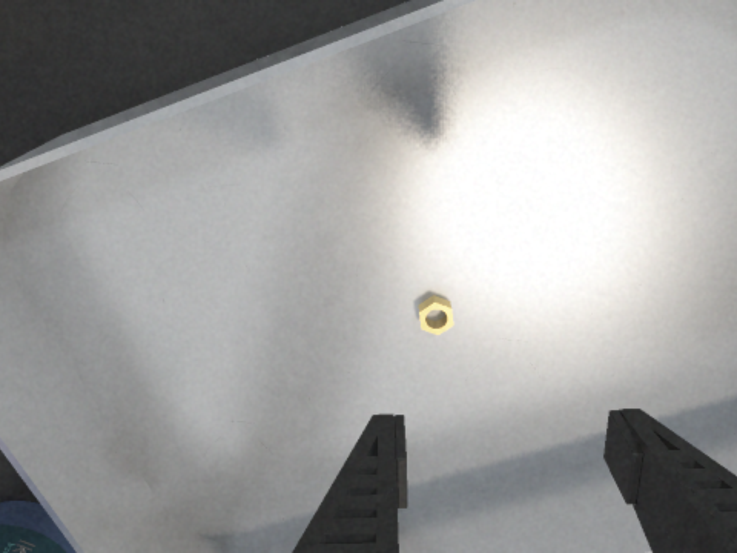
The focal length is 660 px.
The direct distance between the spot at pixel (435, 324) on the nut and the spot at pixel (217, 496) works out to 13 centimetres.
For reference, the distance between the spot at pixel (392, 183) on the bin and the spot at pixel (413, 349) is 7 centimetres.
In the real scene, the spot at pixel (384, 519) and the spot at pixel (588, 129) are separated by 17 centimetres, point to point.
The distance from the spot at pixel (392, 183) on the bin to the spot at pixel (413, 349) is 7 centimetres.
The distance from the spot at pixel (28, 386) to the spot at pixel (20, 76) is 11 centimetres.
